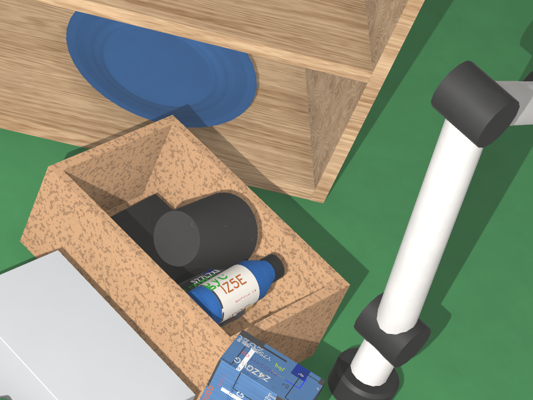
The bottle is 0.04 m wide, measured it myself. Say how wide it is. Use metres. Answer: 0.04 m wide.
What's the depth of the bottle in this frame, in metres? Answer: The depth is 2.05 m.
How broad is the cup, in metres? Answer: 0.07 m wide.
